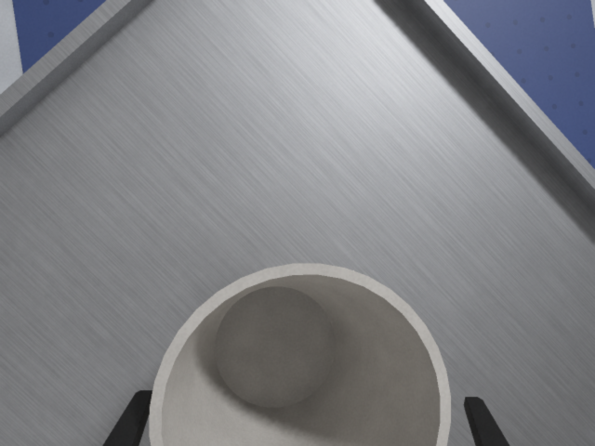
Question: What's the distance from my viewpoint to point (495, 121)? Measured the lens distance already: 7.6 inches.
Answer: 7.6 inches

